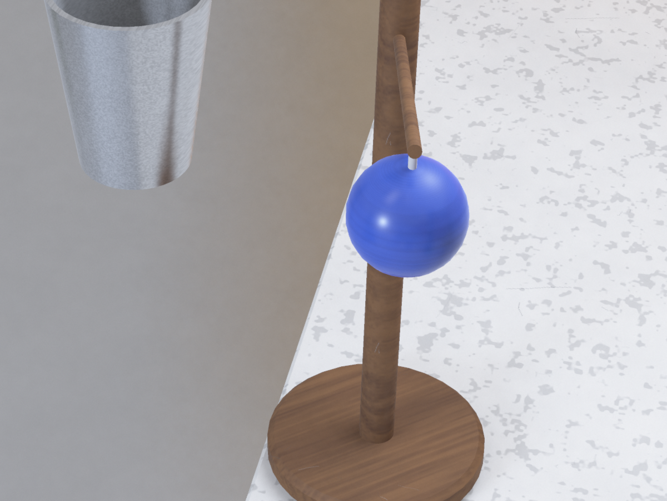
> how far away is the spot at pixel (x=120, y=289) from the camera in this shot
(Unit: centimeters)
204.3
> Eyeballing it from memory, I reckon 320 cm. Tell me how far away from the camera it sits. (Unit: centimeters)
204.3
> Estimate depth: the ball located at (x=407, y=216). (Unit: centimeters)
67.1
